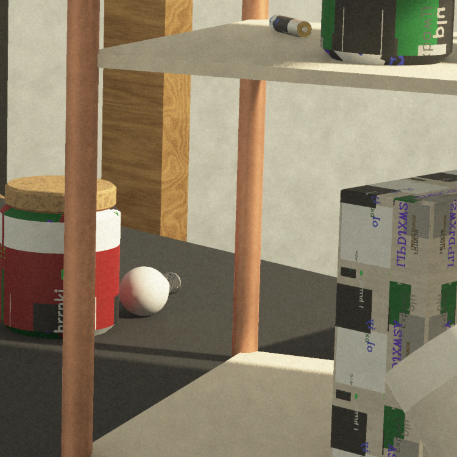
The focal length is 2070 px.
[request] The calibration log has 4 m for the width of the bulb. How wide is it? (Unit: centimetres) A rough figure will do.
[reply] 4 m can't be right. It looks like about 4cm.
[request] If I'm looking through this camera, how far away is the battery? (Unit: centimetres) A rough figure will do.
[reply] 127cm
